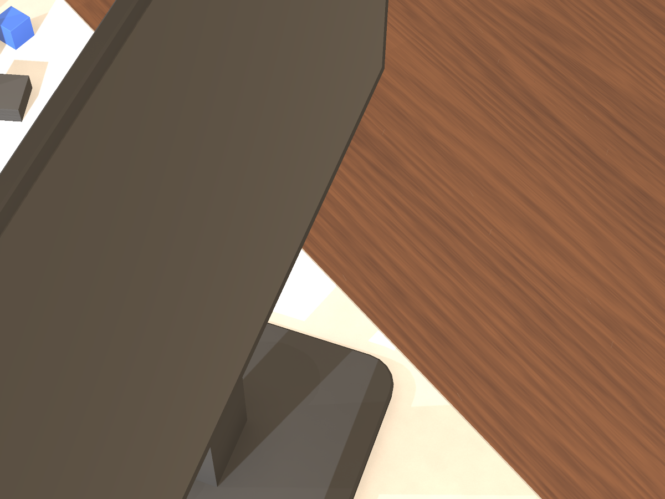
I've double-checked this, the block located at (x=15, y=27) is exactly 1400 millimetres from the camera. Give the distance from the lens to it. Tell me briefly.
1400 millimetres from the camera.

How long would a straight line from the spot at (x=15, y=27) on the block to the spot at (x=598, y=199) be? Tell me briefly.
1371 millimetres

